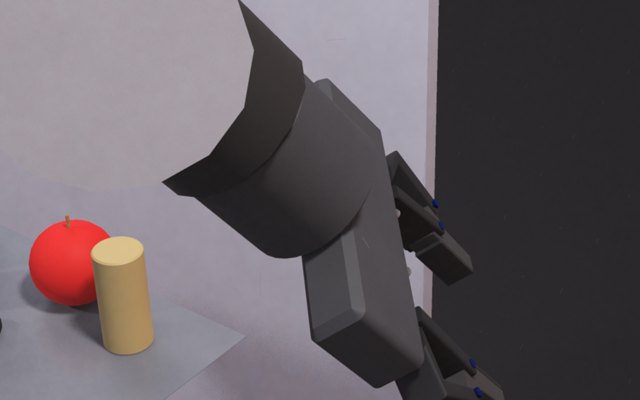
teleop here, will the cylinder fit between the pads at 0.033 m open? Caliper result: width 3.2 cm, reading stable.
Yes.

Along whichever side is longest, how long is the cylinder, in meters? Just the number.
0.077

